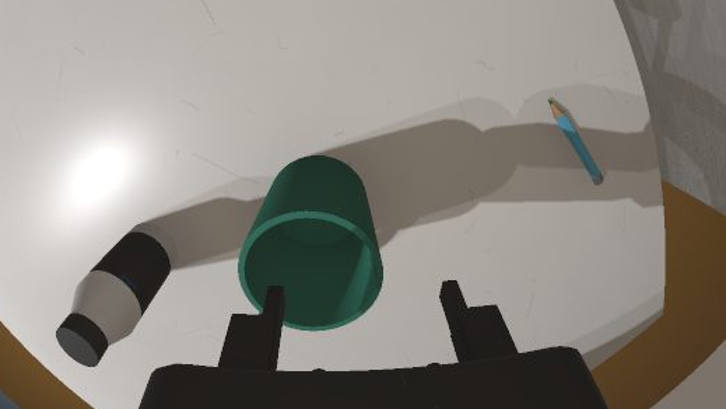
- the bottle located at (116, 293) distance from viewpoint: 6.1 inches.
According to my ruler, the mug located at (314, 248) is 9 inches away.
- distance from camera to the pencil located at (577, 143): 8.4 inches.
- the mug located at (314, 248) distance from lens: 9 inches.
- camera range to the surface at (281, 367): 11.3 inches.
